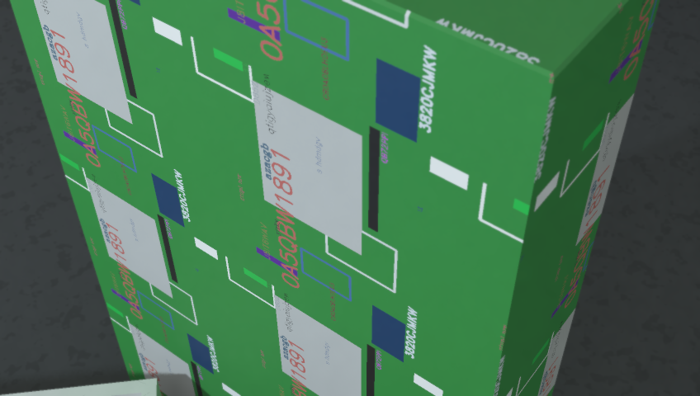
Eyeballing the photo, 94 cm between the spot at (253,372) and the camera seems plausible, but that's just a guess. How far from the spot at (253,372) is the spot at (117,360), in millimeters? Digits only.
160
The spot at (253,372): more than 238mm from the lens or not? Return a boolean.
True
